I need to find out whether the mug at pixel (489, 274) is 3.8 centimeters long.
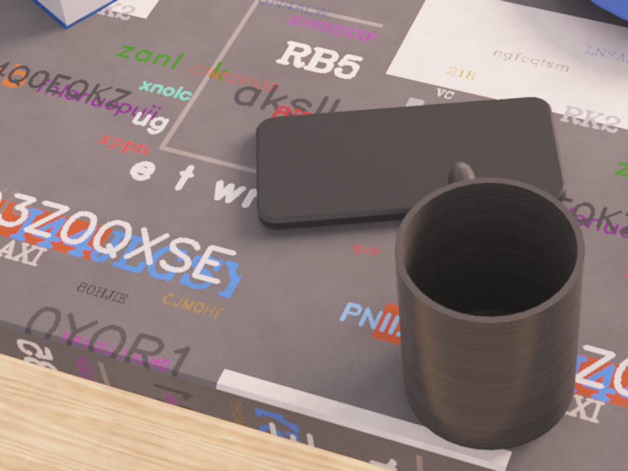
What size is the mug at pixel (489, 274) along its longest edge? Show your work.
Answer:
Distance ≈ 68.0 cm
Opposite edges: (475, 448), (495, 178)
Size in pixels = √((495 - 475)² + (448 - 178)²) = 271 px
Focal length ≈ 1550 px
Physical size = distance · size in pixels / focal length = 68.0 · 271 / 1550 = 11.9 cm
